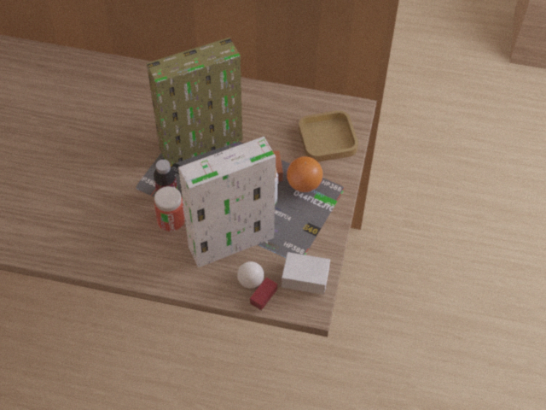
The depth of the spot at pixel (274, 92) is 229 cm.
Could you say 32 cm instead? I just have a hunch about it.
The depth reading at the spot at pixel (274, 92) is 229 cm.
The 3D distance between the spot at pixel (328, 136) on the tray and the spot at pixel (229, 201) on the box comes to 45 cm.
